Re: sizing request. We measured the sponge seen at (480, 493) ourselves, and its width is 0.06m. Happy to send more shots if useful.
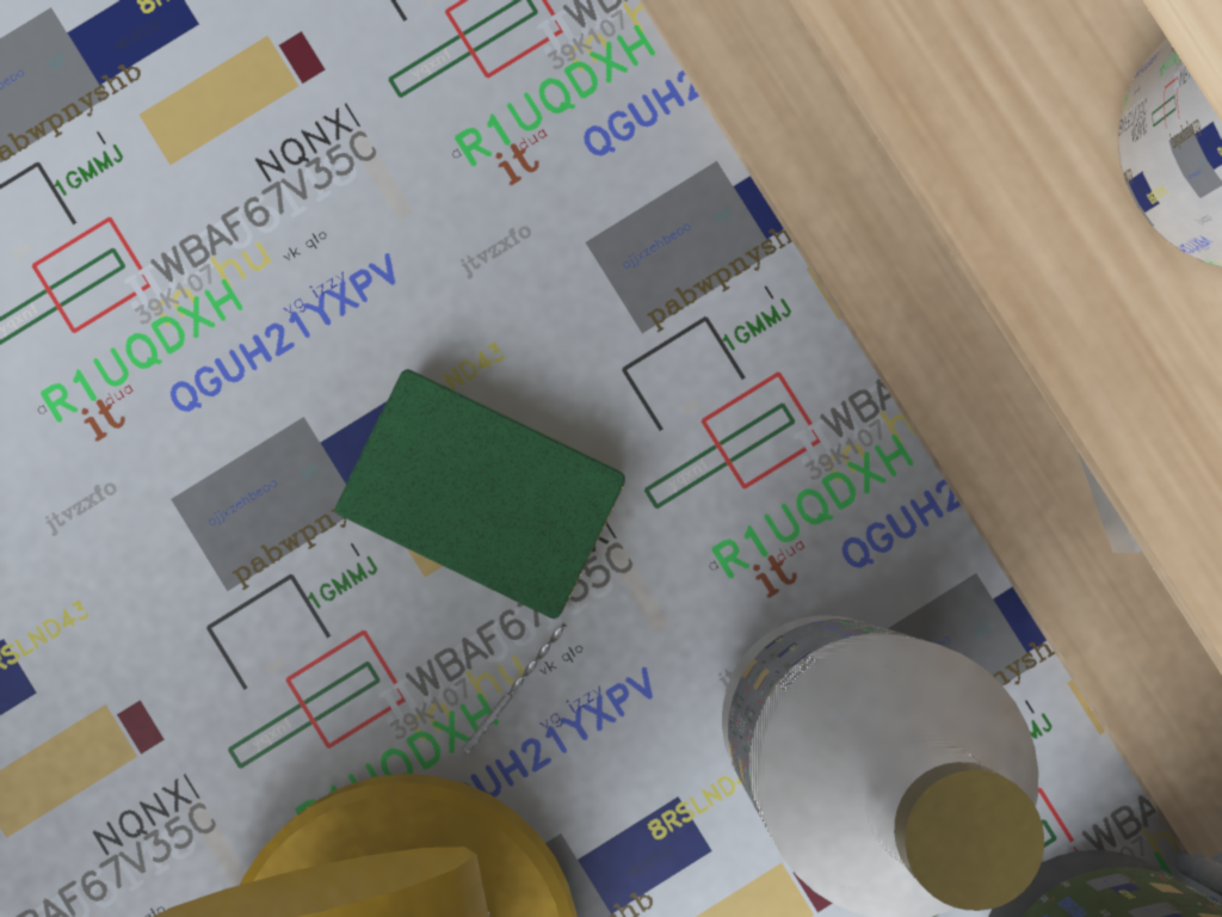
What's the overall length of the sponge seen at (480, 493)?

~0.093m

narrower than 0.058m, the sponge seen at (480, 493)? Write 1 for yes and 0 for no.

0

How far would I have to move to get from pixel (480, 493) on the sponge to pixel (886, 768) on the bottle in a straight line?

~0.272m

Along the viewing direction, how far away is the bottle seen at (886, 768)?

~0.522m

